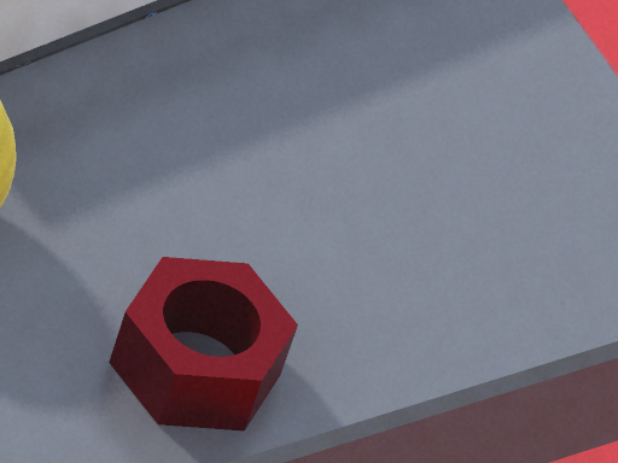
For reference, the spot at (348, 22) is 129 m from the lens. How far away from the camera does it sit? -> 129 m can't be right. It looks like about 129 centimeters.
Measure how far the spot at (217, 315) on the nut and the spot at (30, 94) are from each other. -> around 6 centimeters
